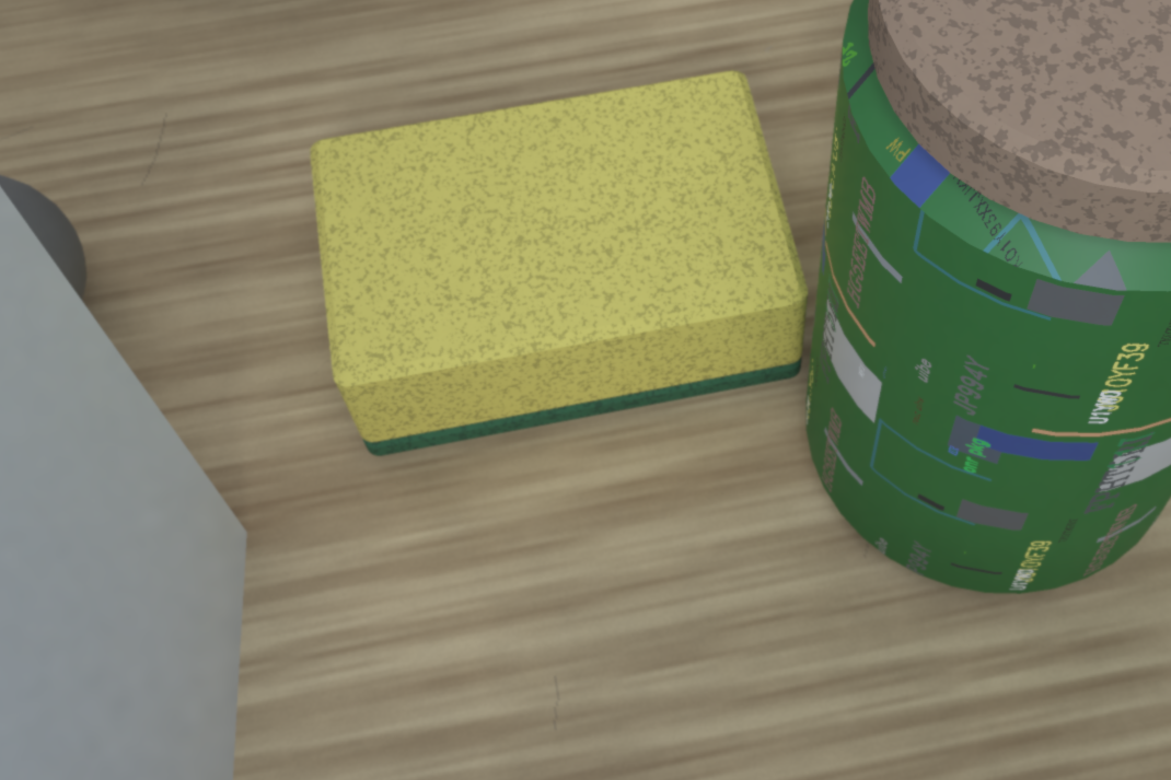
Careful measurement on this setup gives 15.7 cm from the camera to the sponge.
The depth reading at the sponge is 15.7 cm.
